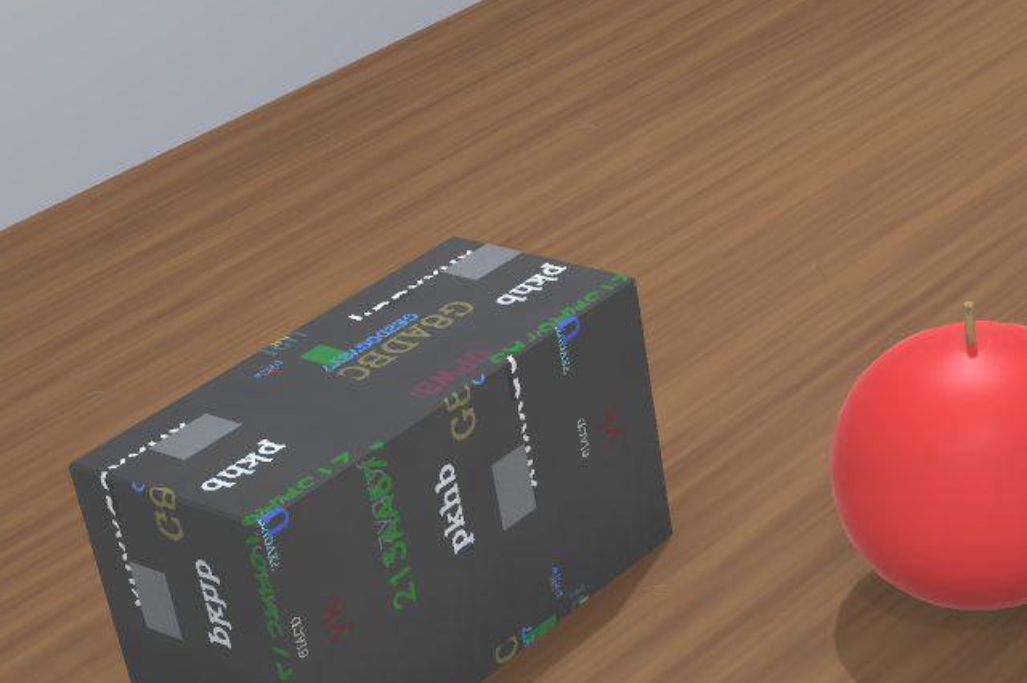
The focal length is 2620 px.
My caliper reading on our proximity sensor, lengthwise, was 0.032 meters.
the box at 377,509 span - 0.149 meters.
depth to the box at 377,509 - 0.599 meters.
